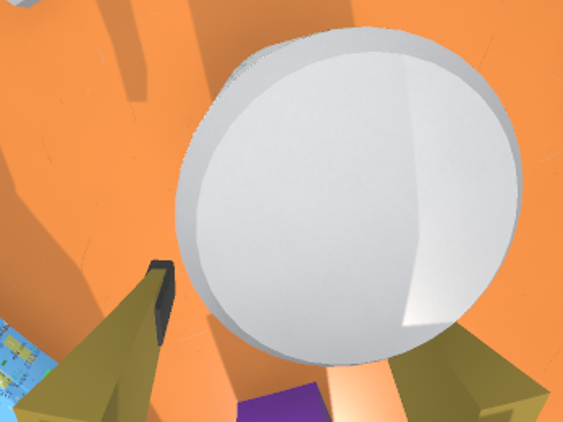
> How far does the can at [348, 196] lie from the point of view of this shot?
Roughly 70 mm.
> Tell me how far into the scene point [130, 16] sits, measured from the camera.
Roughly 164 mm.
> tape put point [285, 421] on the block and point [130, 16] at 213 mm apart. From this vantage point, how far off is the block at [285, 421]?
Roughly 216 mm.
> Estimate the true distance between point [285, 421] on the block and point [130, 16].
213 mm.
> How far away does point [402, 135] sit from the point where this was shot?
Roughly 67 mm.
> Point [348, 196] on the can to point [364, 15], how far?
Roughly 133 mm.
